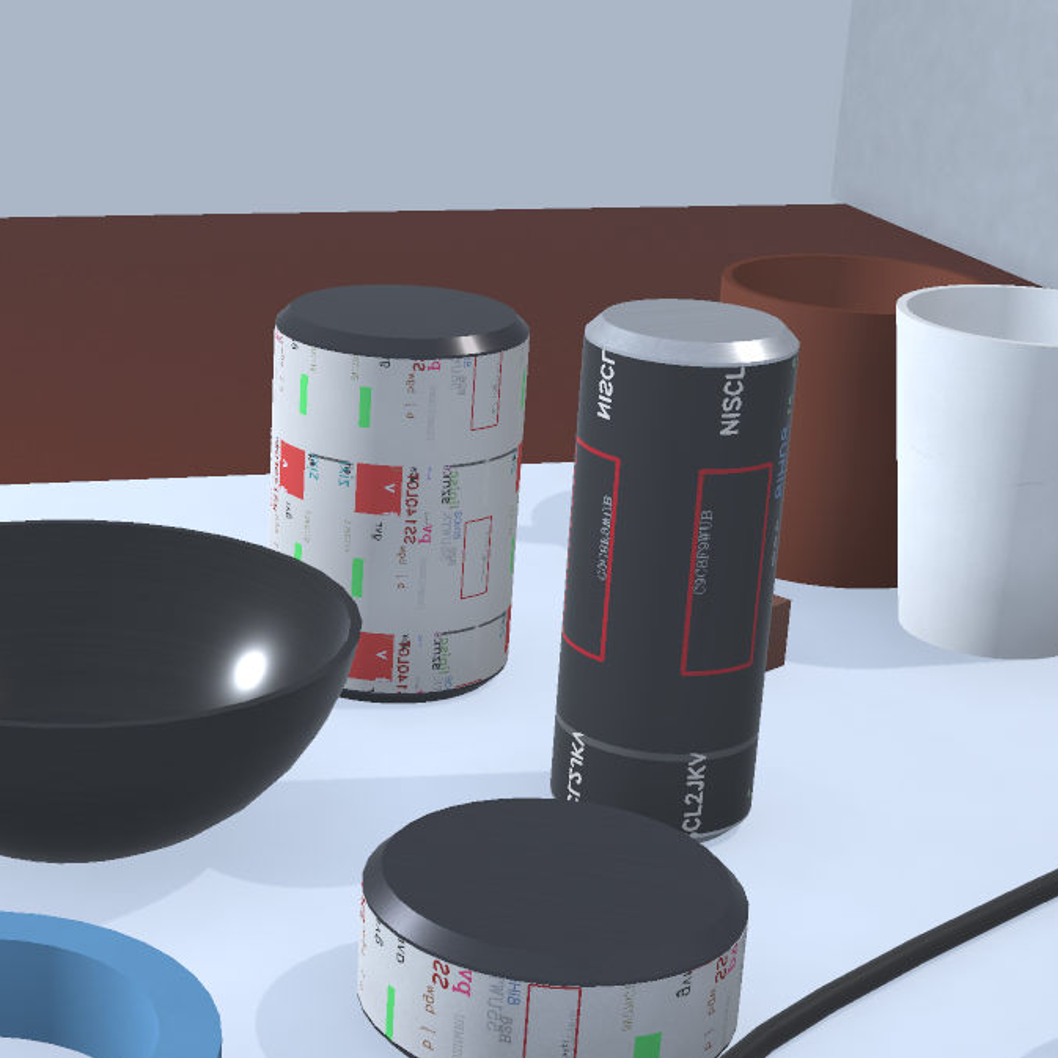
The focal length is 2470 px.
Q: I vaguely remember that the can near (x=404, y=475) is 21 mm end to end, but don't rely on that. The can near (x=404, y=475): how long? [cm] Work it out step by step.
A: Depth ≈ 72.5 cm
Edges: (377, 701), (405, 285)
Size in pixels = sqrt((405 - 377)^2 + (701 - 285)^2) = 417 px
True size = depth * size in pixels / focal length = 72.5 * 417 / 2470 = 12.2 cm
